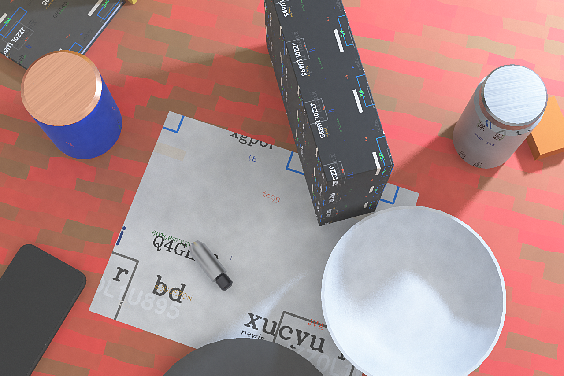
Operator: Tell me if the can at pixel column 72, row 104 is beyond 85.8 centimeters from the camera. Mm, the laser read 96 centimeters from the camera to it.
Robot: Yes
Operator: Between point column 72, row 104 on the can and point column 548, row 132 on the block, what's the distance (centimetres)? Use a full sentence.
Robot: Measured point to point, point column 72, row 104 on the can and point column 548, row 132 on the block are 57.2 centimeters apart.
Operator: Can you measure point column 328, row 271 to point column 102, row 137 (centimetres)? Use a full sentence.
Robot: Between point column 328, row 271 and point column 102, row 137, the distance is 31.4 centimeters.
